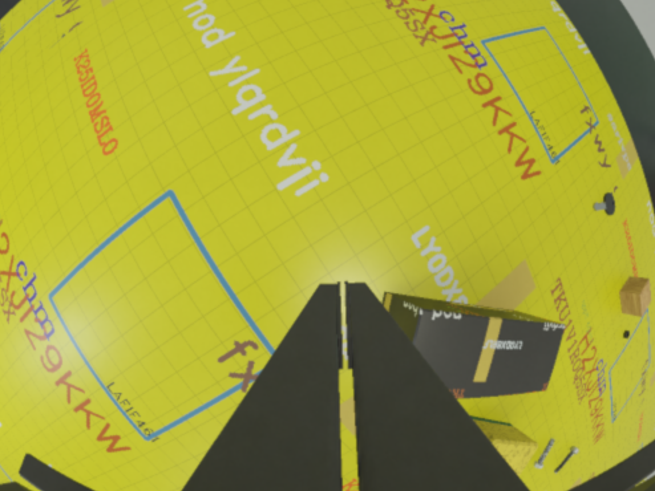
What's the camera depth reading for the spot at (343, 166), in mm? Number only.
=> 164
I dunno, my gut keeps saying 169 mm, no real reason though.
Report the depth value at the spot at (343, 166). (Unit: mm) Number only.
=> 164
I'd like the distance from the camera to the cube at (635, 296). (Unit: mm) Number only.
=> 185
